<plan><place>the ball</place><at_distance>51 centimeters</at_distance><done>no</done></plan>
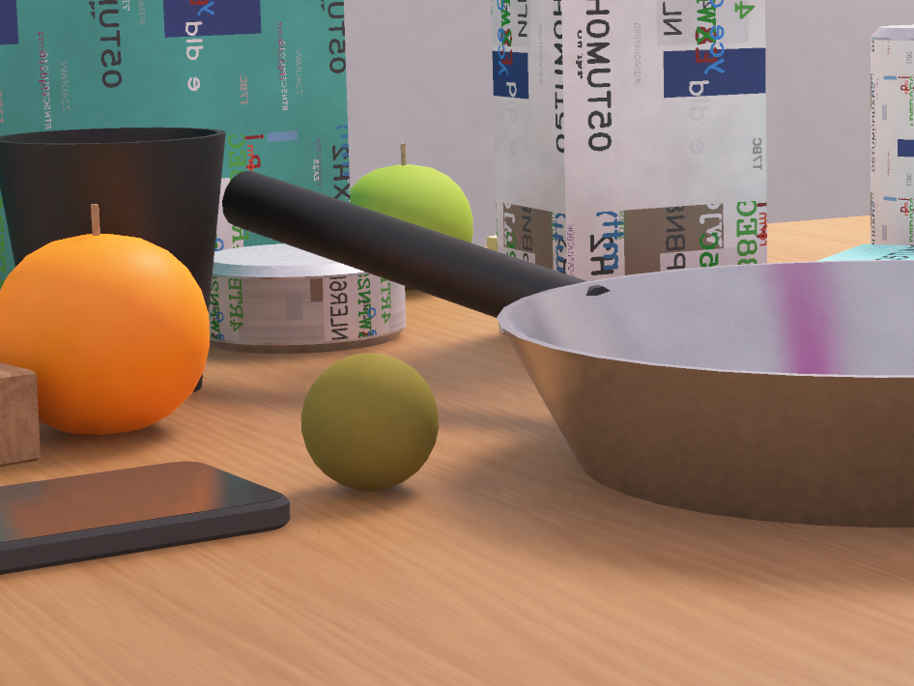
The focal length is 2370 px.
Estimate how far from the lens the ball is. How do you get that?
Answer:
Physical size ≈ 3.9 cm
Edge pixels: (301, 422), (438, 422)
Size in the image = 438 - 301 = 137 px
Depth = focal length * physical size / size in the image = 2370 * 3.9 / 137 = 67.5 cm
